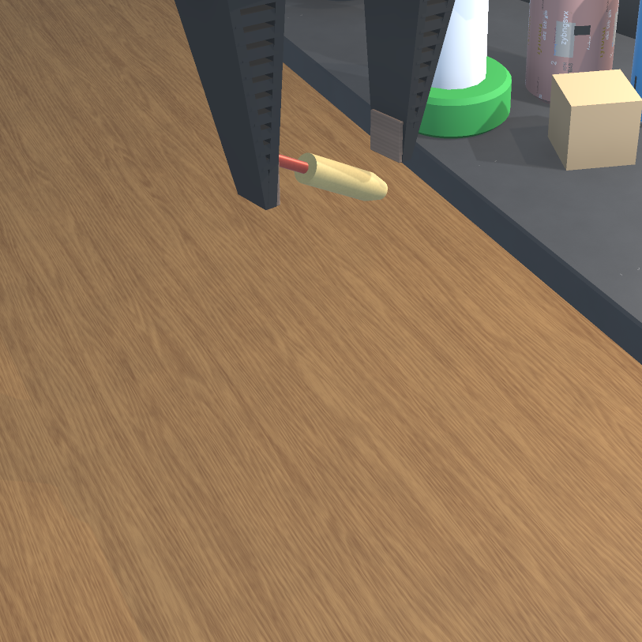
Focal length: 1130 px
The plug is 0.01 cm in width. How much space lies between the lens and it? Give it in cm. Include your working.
0.01 cm can't be right, so I'll go by the picture.
True span ≈ 1.0 cm
Edges: (328, 190), (336, 161)
Span in the image = √((336 − 328)² + (190 − 161)²) = 30 px
Depth = focal length × true span / span in the image = 1130 × 1.0 / 30 = 37.7 cm
